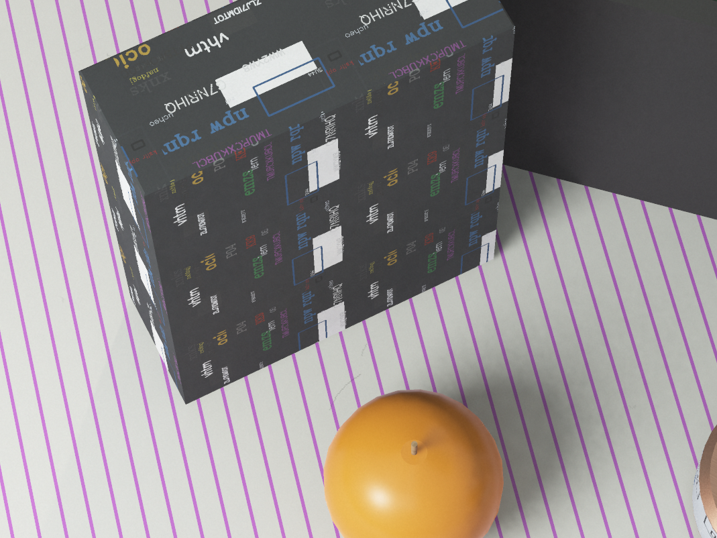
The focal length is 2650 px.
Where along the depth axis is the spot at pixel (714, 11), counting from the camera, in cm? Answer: It's roughly 103.5 centimeters from the lens.
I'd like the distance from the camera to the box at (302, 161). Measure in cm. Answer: Somewhere near 99.3 centimeters.
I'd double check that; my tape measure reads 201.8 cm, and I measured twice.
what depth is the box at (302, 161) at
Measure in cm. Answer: Depth: 201.8 centimeters.
